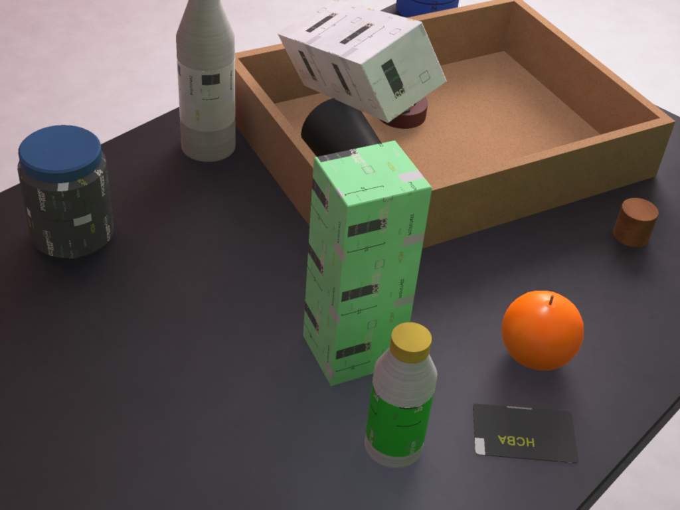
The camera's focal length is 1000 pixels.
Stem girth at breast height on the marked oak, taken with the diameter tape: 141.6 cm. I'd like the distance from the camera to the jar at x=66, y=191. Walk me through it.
True size ~ 7.8 cm
Opposite edges: (23, 198), (108, 184)
Size in the image = sqrt((108 - 23)**2 + (198 - 184)**2) = 86 px
Distance from the camera = focal length * true size / size in the image = 1000 * 7.8 / 86 = 90.7 cm
